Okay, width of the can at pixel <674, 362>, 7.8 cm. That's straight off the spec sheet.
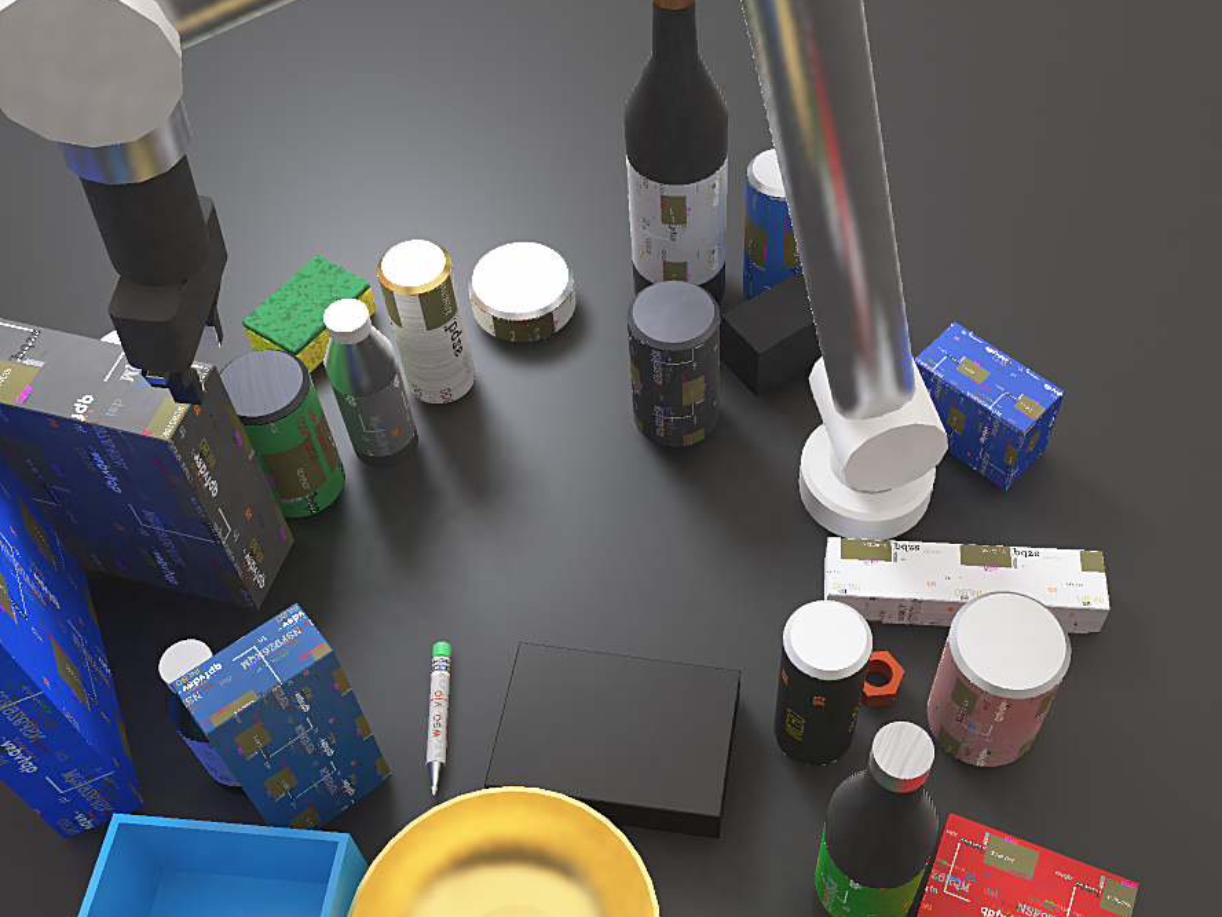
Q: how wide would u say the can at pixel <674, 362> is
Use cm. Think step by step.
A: Physical size = 7.8 cm (from the question)
Answer: 7.8 cm
